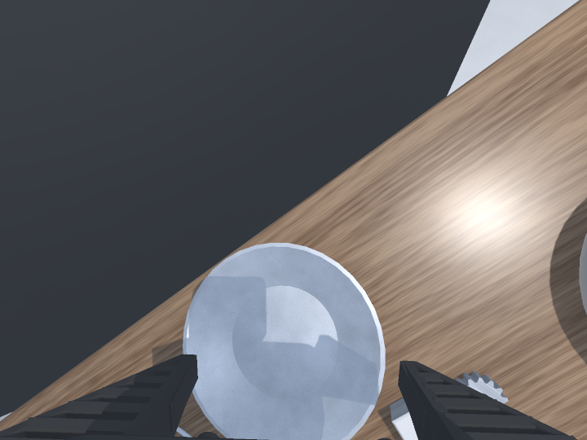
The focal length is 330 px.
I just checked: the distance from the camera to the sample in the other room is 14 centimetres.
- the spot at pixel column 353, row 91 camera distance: 50 centimetres
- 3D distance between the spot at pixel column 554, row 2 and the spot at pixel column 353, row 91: 96 centimetres
